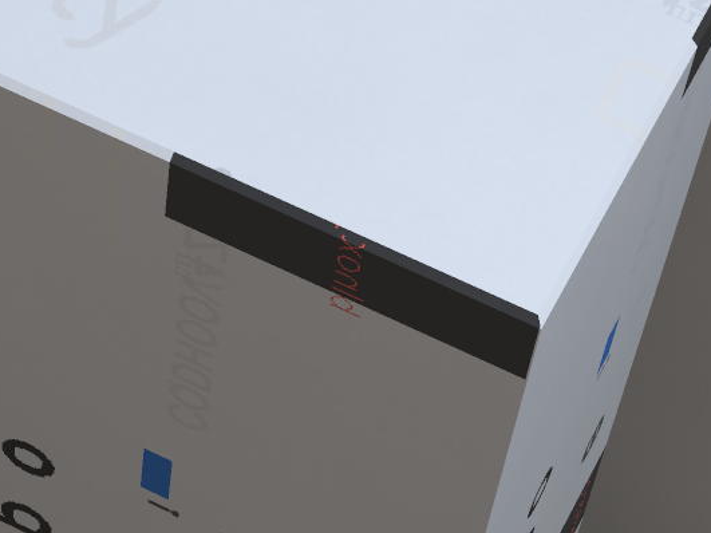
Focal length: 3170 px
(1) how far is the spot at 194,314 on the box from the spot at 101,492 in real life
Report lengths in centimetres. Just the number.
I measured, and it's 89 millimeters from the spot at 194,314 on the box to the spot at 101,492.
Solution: 8.9
